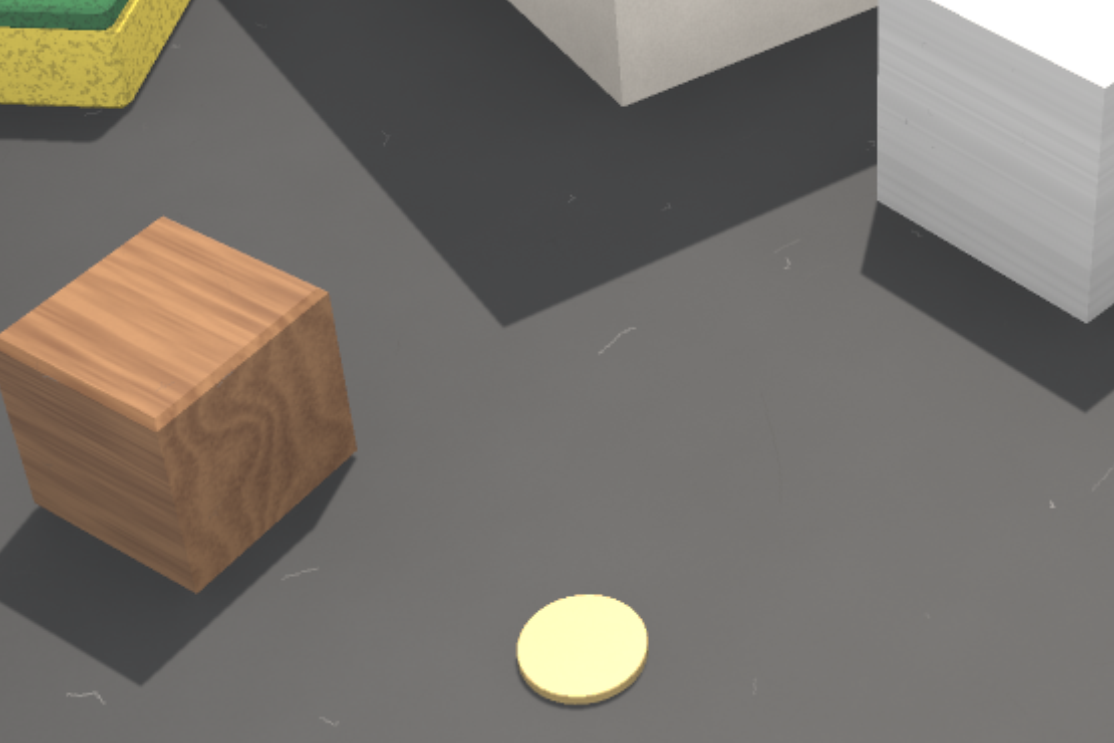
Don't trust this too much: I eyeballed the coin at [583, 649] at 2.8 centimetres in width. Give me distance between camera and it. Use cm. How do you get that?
Real size ≈ 2.1 cm
Opposite edges: (516, 649), (647, 649)
Size in pixels = 647 - 516 = 131 px
Focal length ≈ 2200 px
Distance = focal length × real size / size in pixels = 2200 × 2.1 / 131 = 35.3 cm
